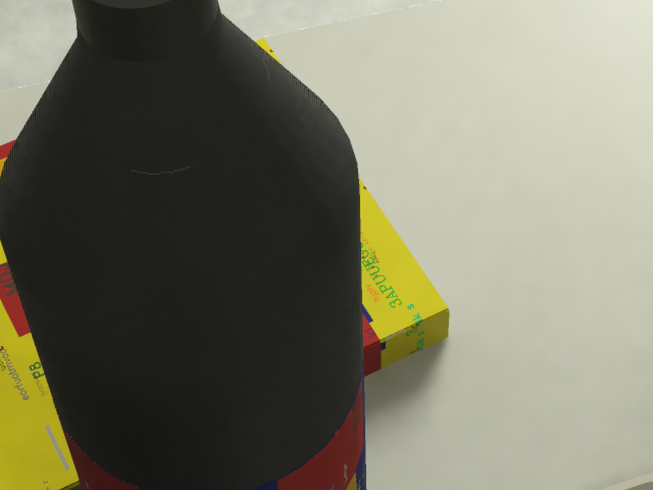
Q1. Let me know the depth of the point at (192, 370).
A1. Its depth is about 38.4 cm.

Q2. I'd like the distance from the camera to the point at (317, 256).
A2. Depth: 38.1 cm.

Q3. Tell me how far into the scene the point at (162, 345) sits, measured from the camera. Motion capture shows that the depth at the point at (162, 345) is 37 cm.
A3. 37 cm from the camera.

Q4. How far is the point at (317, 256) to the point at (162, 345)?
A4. Straight line: 4.1 cm.

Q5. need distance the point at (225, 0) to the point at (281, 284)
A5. Straight line: 135.5 cm.

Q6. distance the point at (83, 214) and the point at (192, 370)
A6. I get 4.6 cm.

